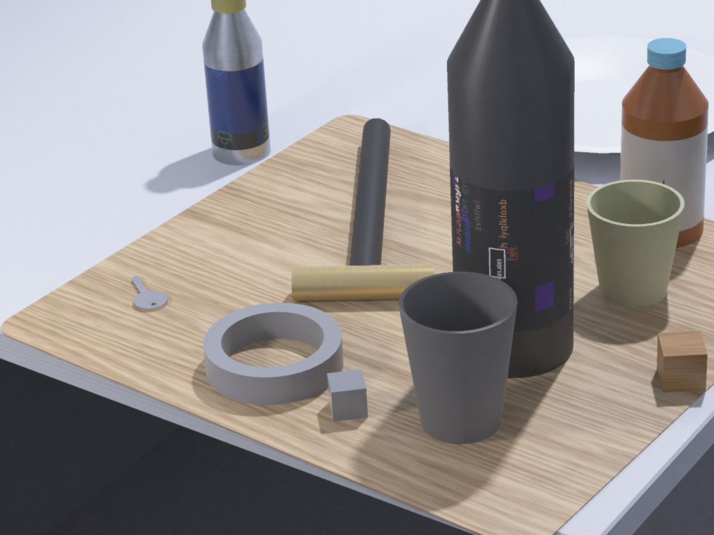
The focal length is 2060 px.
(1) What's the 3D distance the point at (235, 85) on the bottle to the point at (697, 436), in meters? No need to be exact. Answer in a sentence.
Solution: The distance is about 0.6 meters.
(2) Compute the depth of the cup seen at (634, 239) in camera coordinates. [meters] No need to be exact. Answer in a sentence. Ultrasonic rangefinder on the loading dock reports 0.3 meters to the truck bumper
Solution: The depth is 1.5 meters.
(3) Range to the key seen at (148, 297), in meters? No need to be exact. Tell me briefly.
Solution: Looks like 1.6 meters.
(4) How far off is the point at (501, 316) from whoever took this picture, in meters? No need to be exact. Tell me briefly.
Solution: Depth: 1.4 meters.
